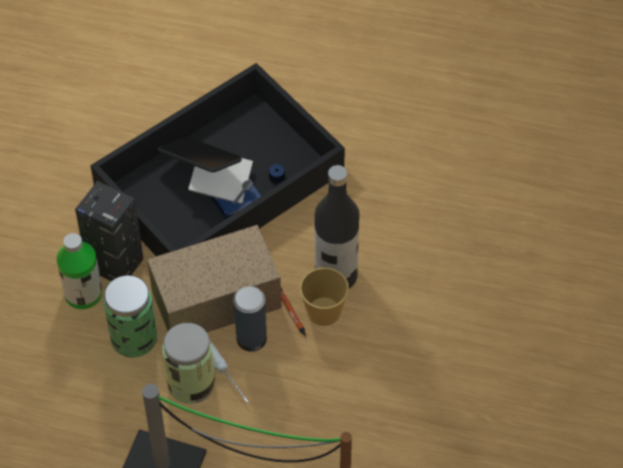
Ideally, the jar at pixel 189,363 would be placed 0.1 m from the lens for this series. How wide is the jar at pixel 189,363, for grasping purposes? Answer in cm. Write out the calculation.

Distance from the camera ≈ 284.7 cm
Edges: (165, 365), (212, 360)
Span in the image = √((212 - 165)² + (365 - 360)²) = 47 px
Focal length ≈ 1740 px
Actual span = distance from the camera × span in the image / focal length = 284.7 × 47 / 1740 = 7.7 cm
